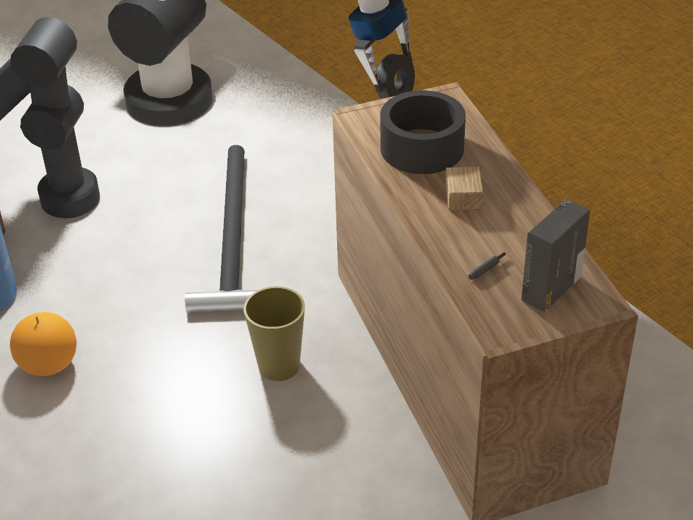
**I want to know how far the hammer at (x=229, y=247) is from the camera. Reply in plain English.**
Around 171 cm.

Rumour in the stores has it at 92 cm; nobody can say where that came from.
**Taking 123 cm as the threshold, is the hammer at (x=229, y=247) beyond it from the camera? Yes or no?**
Yes.

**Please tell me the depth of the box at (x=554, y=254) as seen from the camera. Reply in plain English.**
It's 122 cm away.

